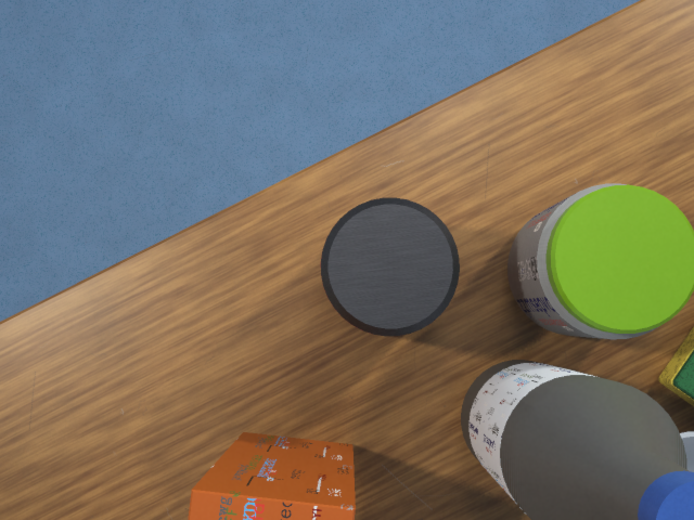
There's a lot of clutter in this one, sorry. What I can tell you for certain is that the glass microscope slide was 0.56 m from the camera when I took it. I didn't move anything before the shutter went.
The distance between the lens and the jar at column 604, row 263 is 0.47 m.
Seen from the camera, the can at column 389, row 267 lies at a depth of 0.48 m.
